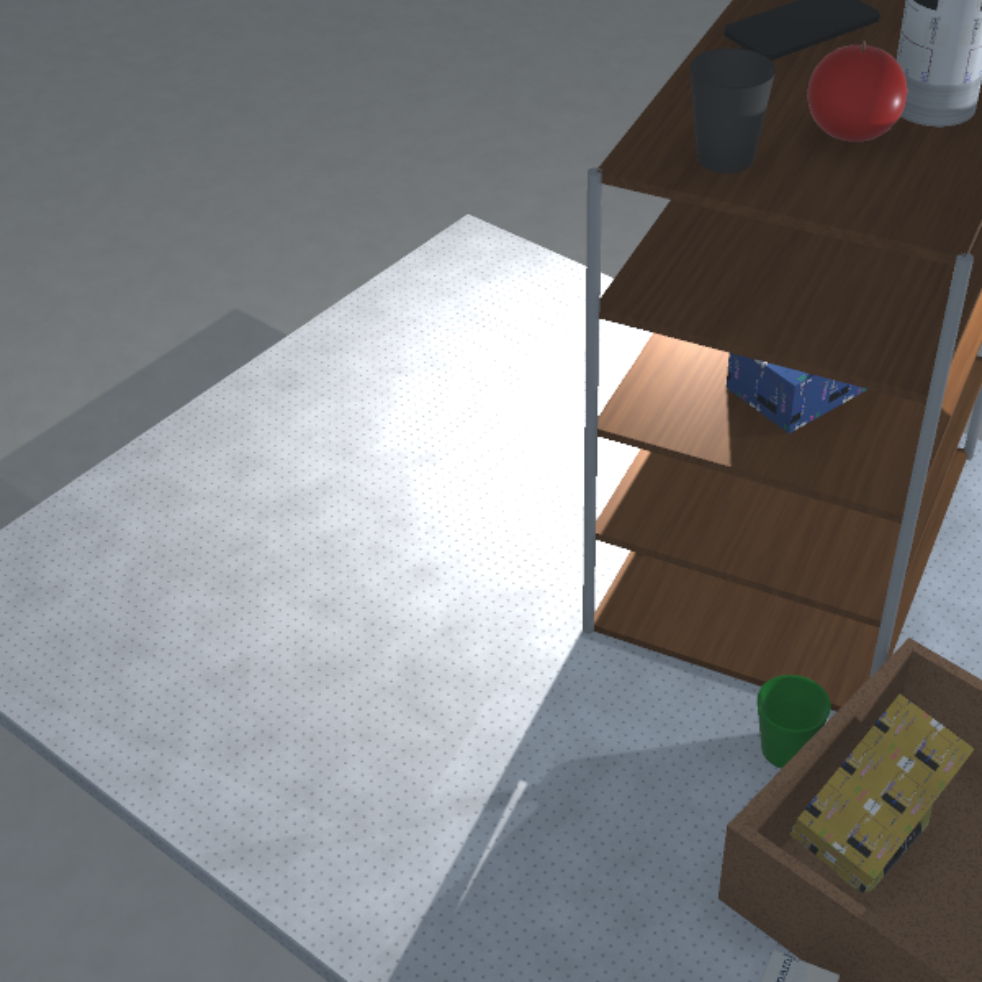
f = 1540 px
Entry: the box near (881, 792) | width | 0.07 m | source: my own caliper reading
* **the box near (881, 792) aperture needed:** 0.07 m
